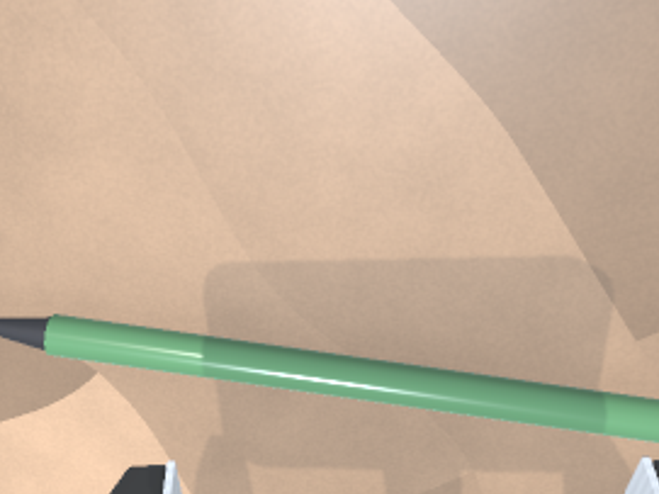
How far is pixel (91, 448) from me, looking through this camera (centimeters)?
16
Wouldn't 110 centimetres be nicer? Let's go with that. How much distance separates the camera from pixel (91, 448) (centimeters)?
16
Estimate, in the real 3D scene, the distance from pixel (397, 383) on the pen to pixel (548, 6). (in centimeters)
6.3
